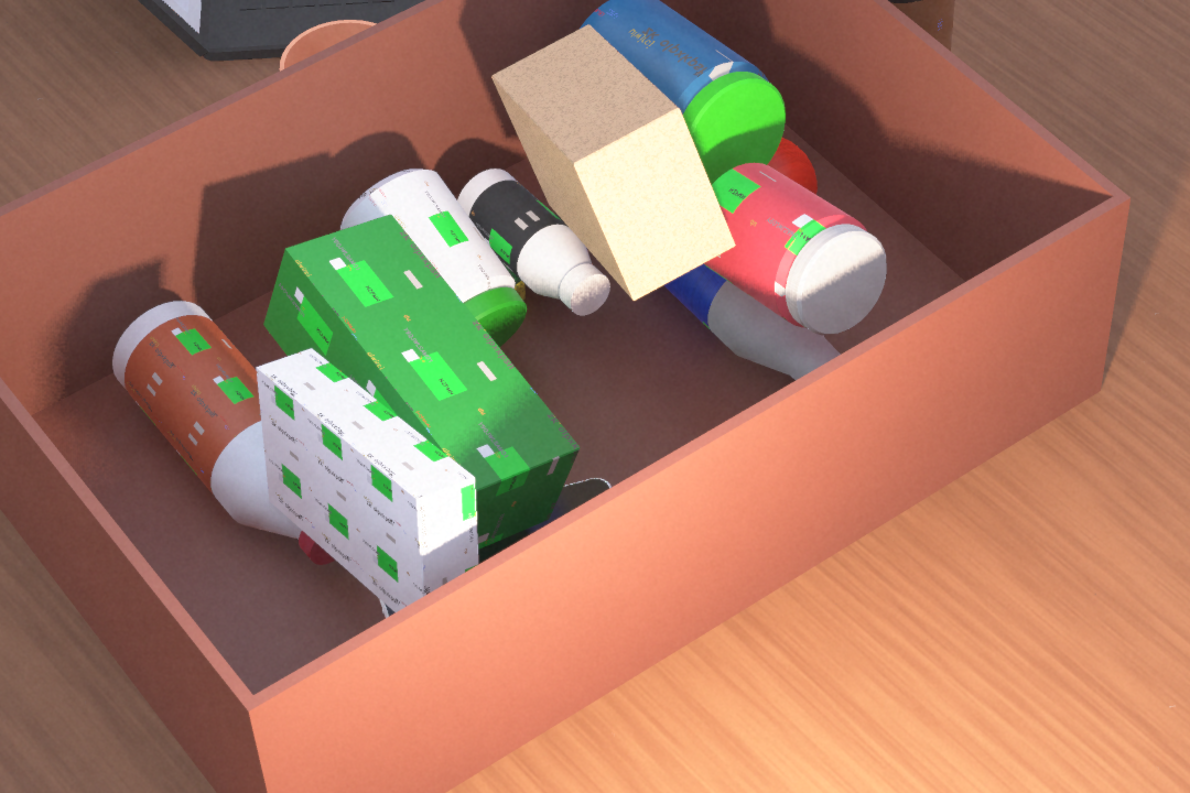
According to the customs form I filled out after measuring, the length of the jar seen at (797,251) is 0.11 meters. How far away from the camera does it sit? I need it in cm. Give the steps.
Real size = 11.0 cm (as stated)
Opposite edges: (720, 208), (875, 303)
Size in the image = √((875 - 720)² + (303 - 208)²) = 182 px
Focal length ≈ 2760 px
Distance = focal length × real size / size in the image = 2760 × 11.0 / 182 = 166.8 cm
